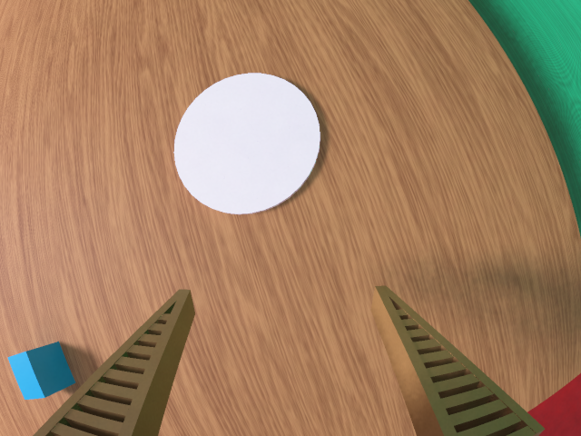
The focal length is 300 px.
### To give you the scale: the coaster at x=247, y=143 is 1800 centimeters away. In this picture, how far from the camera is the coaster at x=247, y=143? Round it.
That 1800 centimeters doesn't fit this picture. I'd estimate 18 centimeters.

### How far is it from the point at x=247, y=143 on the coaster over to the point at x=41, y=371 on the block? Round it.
approx. 24 centimeters

